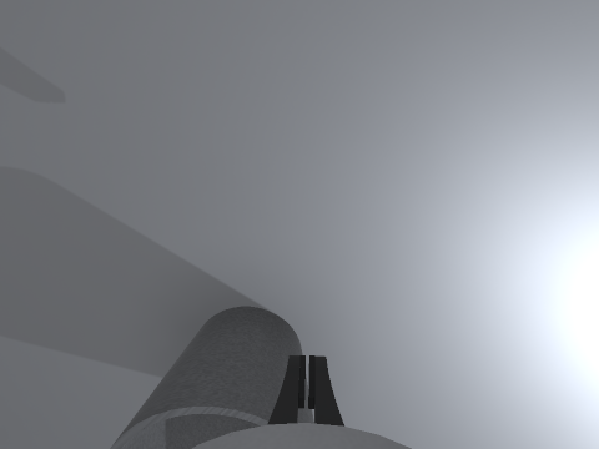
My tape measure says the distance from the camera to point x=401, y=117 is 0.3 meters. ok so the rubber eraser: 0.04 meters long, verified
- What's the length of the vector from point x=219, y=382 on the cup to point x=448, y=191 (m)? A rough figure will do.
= 0.18
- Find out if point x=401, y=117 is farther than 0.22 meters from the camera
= Yes
